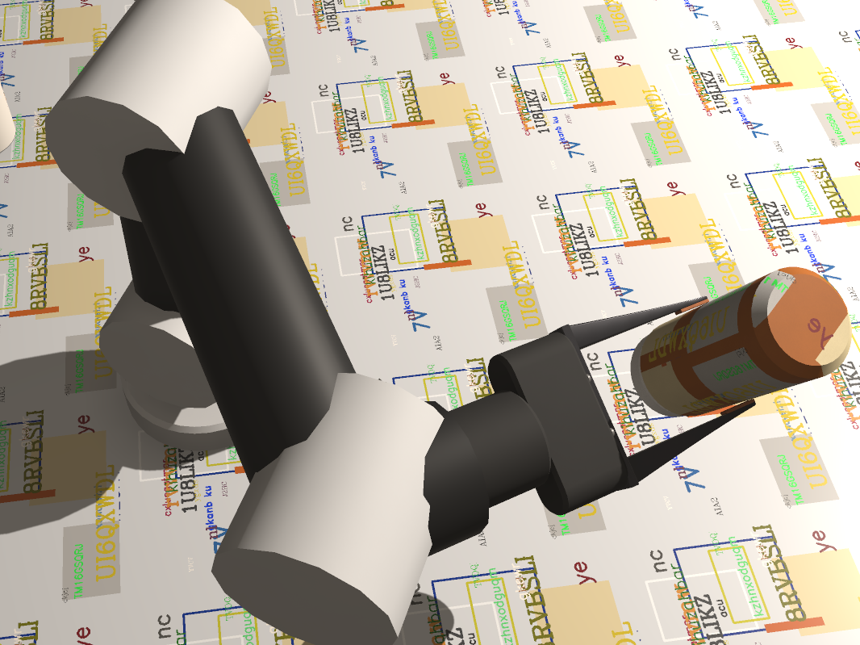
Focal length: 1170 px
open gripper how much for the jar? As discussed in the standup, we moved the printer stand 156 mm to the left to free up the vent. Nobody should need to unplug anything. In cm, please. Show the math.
Depth ≈ 69.5 cm
Edge pixels: (723, 296), (756, 396)
Size in the image = √((756 − 723)² + (396 − 296)²) = 105 px
Real size = depth × size in the image ÷ focal length = 69.5 × 105 ÷ 1170 = 6.2 cm
